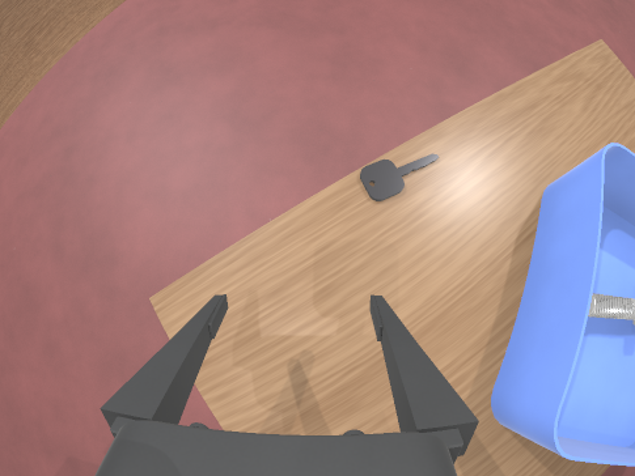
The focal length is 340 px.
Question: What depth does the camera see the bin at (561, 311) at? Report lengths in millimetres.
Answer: ~147 millimeters.

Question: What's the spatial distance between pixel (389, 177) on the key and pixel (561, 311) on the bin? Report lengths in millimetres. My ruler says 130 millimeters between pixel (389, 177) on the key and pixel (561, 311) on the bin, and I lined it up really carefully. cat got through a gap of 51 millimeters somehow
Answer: 130 millimeters.

